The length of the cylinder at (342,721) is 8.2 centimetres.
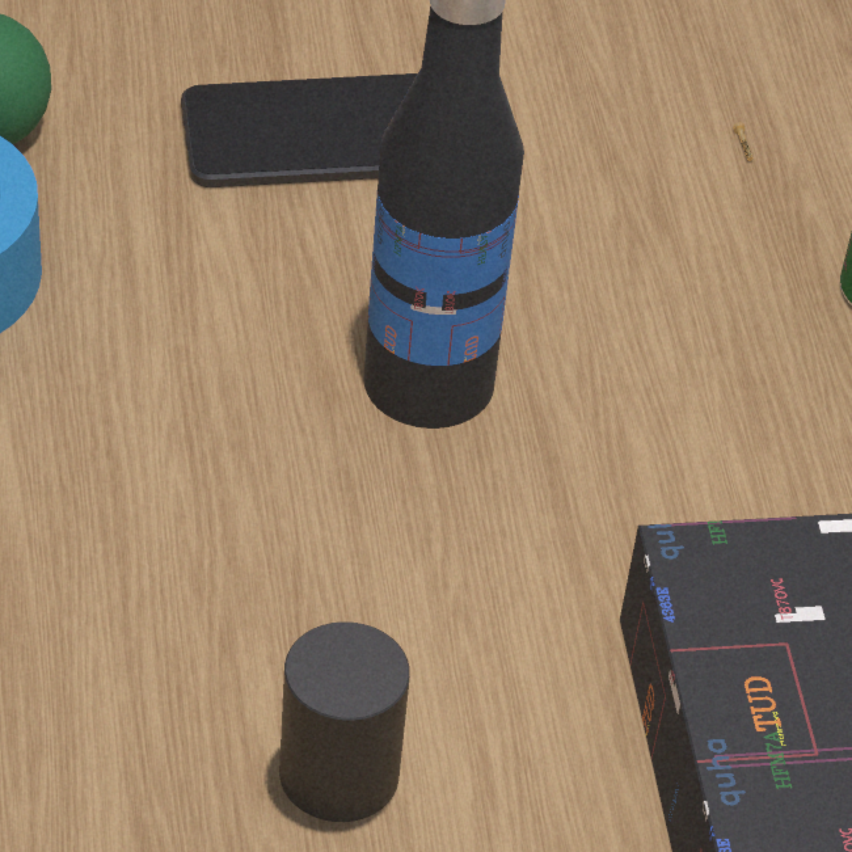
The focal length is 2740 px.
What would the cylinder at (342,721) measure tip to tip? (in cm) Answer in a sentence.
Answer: It's 8.2 centimetres long.
